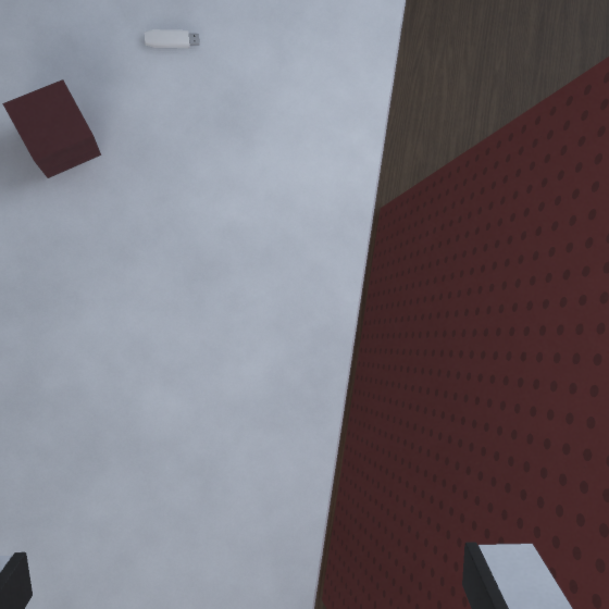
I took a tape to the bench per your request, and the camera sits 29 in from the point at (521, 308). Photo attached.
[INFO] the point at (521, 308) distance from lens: 29 in
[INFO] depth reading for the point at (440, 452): 34.5 in
